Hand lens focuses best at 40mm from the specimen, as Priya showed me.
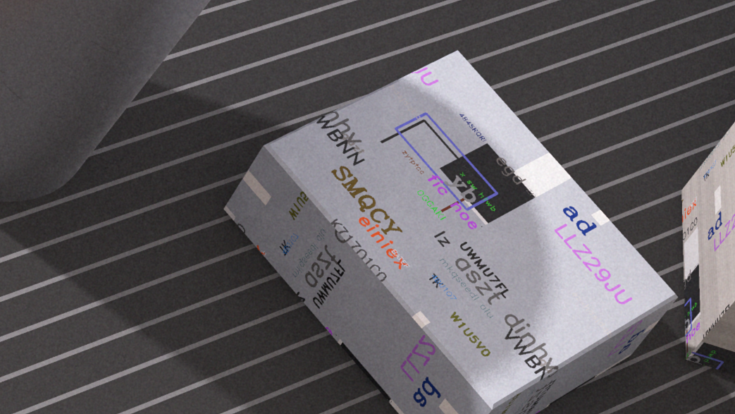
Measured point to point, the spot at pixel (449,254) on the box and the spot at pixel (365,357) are 31mm apart.
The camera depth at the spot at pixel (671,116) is 902mm.
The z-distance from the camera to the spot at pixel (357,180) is 802mm.
